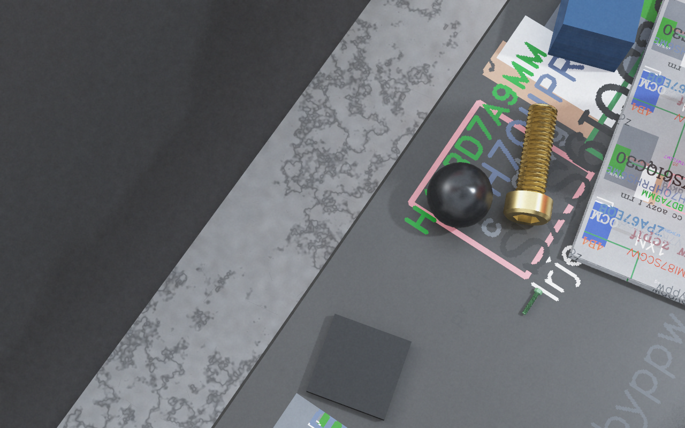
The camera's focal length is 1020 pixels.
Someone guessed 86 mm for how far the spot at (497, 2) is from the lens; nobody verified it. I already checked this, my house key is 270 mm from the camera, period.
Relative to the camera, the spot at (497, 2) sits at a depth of 1587 mm.
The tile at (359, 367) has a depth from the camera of 645 mm.
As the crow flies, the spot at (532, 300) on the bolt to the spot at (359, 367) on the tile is 122 mm.
